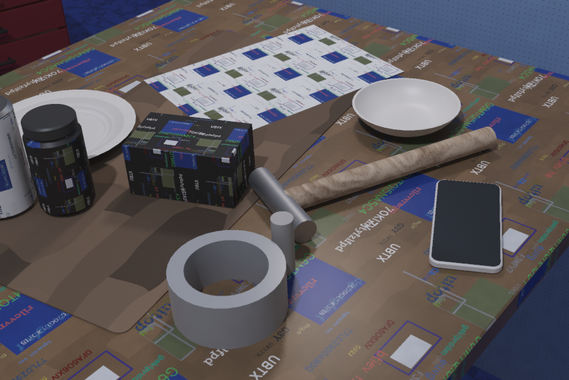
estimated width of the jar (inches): 2.3
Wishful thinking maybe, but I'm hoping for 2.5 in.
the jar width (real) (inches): 2.3
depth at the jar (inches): 31.9
